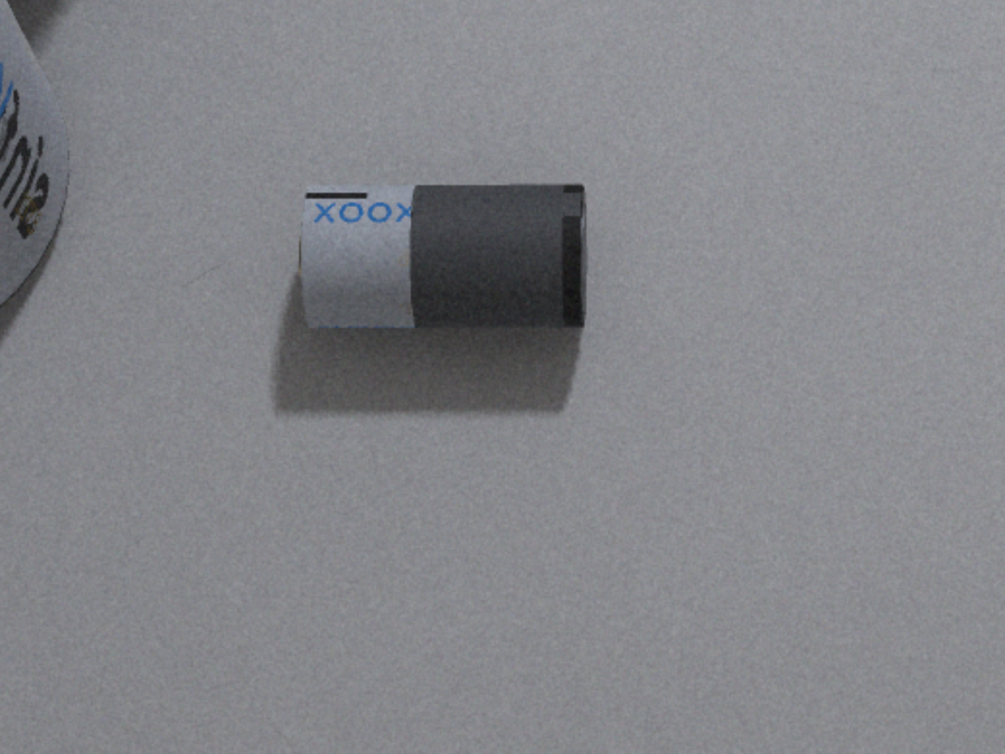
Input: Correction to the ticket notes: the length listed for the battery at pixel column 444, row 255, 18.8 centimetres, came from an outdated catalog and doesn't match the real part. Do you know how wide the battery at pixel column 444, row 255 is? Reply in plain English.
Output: About 2.5 centimetres across.
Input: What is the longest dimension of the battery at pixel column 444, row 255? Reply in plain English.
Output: I'd put the battery at pixel column 444, row 255 at 5 centimetres.
